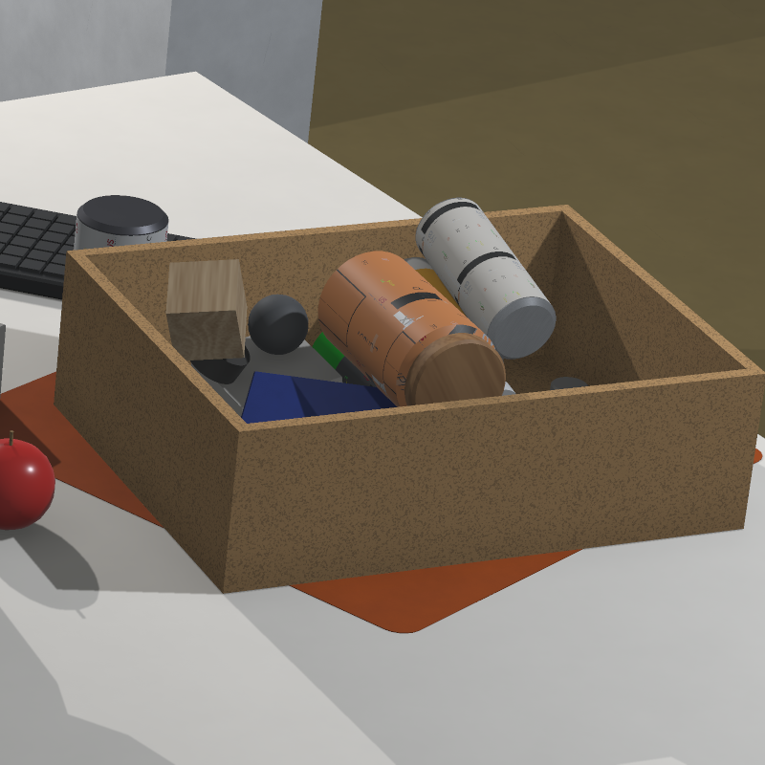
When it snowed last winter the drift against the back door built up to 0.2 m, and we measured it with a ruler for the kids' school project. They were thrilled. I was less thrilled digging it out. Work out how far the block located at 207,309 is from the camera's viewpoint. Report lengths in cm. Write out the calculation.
True size ≈ 5.6 cm
Edges: (166, 312), (245, 308)
Apparent size = √((245 − 166)² + (312 − 308)²) = 79 px
Focal length ≈ 5120 px
Distance = focal length × true size / apparent size = 5120 × 5.6 / 79 = 362.9 cm
